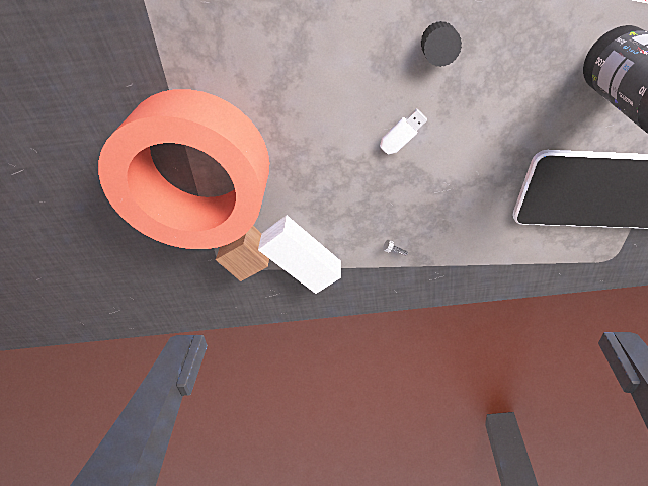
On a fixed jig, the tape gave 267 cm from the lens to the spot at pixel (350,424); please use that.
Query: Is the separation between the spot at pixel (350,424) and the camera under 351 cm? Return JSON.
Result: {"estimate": true}
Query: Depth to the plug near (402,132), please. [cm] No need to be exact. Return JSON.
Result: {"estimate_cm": 41}
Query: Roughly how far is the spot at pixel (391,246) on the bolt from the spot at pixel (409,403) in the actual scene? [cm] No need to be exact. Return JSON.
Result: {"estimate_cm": 226}
